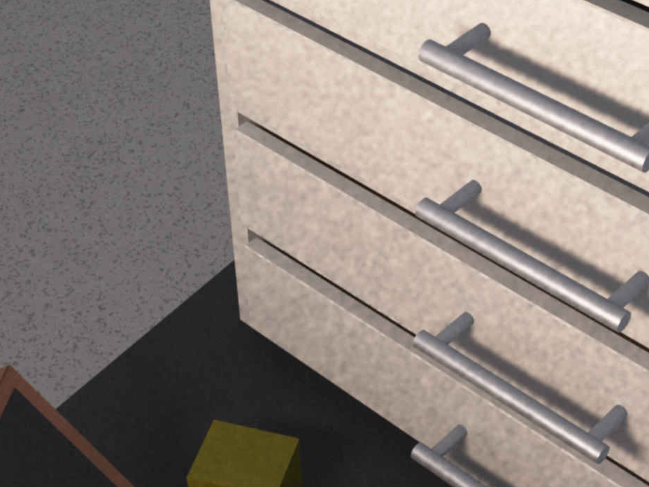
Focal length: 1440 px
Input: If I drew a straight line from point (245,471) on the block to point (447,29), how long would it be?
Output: 0.296 metres
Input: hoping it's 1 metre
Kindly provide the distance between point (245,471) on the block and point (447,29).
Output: 0.296 metres
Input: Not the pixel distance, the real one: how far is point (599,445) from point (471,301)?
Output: 0.111 metres
